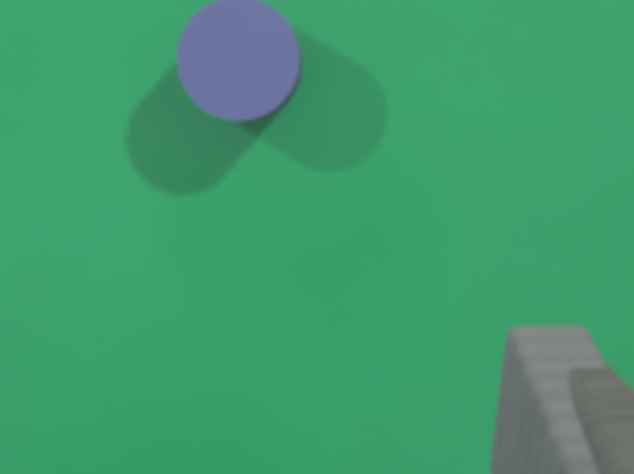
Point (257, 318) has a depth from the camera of 23 centimetres.
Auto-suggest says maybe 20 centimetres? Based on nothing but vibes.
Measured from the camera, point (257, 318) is 23 centimetres away.
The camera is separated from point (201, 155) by 22 centimetres.
